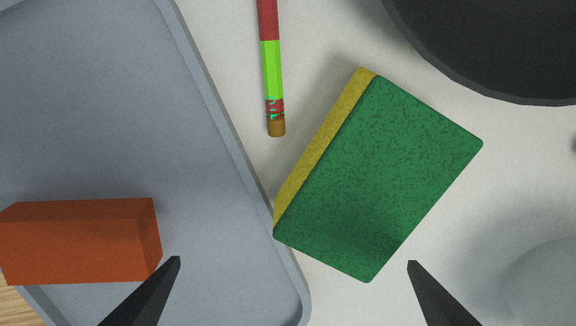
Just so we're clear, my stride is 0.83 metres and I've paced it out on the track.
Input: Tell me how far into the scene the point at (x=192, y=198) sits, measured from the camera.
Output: Roughly 0.2 metres.
